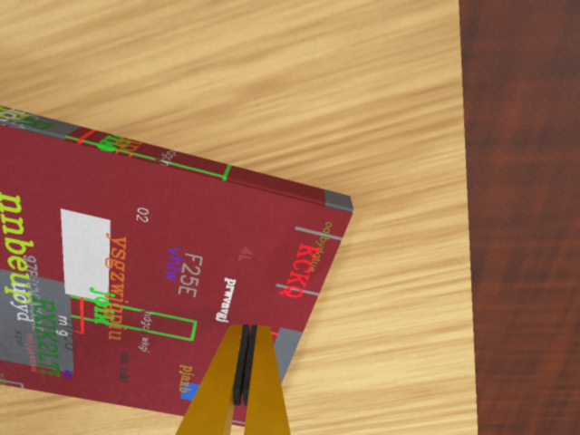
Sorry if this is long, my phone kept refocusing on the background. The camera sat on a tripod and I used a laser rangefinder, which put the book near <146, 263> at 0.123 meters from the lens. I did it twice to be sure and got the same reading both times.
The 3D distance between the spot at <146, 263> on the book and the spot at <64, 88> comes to 0.057 meters.
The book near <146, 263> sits 0.123 meters from the camera.
